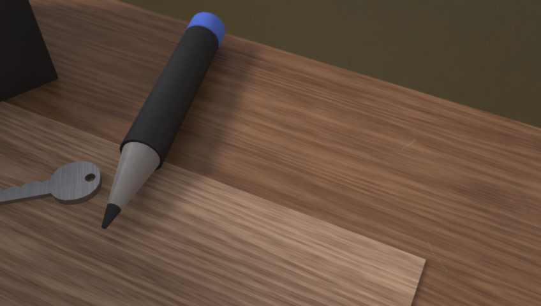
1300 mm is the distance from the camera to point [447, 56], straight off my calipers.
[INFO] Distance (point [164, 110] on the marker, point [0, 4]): 78 mm
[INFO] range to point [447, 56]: 1300 mm
